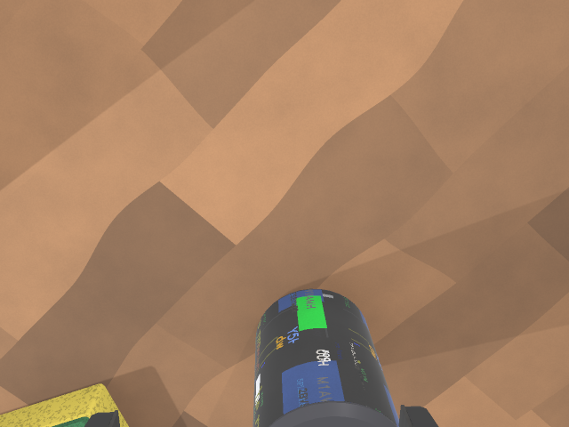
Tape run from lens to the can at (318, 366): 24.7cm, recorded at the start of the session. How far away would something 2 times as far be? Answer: 49.4cm
